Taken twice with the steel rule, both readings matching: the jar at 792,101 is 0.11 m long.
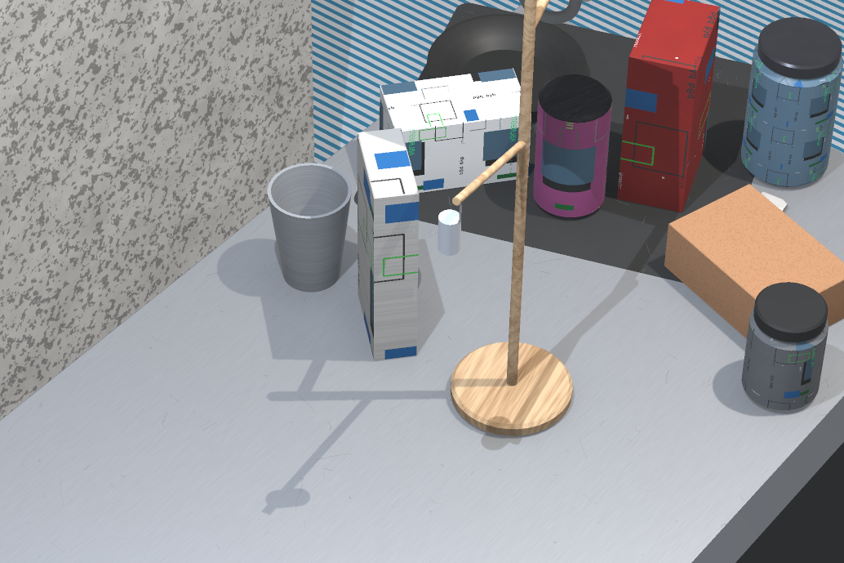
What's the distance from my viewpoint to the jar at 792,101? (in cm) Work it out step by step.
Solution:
Real size = 11.0 cm (as stated)
Opposite edges: (780, 186), (804, 18)
Apparent size = sqrt((804 - 780)^2 + (186 - 18)^2) = 170 px
Focal length: about 2630 px
Depth = focal length * real size / apparent size = 2630 * 11.0 / 170 = 170.2 cm
